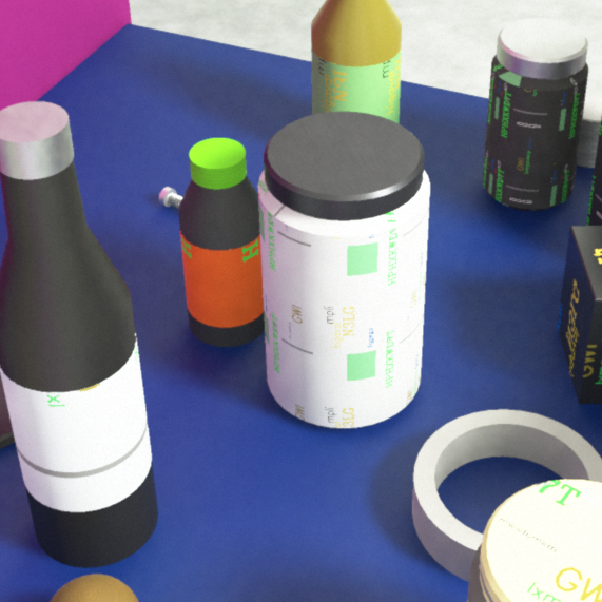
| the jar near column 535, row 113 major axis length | 124 mm |
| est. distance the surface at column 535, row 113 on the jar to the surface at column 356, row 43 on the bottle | 122 mm |
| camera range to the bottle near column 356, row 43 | 815 mm |
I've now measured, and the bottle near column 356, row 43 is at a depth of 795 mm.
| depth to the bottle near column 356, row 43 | 795 mm |
